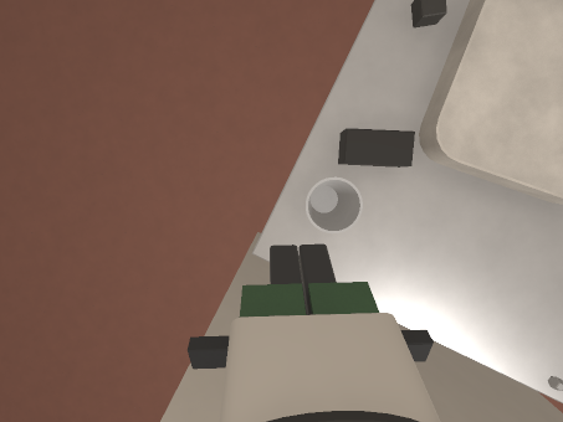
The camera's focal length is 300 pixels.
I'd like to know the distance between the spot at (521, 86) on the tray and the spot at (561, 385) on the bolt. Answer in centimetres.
Approx. 43 cm.
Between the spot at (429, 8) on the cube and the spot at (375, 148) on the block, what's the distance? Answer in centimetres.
Approx. 19 cm.
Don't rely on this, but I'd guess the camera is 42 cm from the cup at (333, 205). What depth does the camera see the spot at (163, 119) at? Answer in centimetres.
Approx. 119 cm.
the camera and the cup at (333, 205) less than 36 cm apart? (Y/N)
N.
